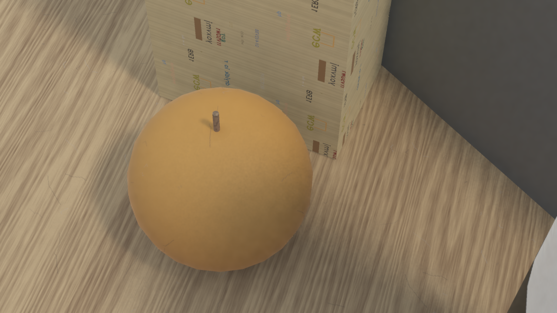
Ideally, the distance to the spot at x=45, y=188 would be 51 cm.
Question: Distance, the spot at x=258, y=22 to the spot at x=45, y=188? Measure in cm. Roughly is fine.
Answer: 13 cm.

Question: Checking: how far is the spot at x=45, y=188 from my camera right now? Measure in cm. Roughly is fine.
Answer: 42 cm.

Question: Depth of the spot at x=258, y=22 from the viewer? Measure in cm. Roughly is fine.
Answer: 38 cm.

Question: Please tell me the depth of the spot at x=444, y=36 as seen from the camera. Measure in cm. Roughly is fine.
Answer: 41 cm.

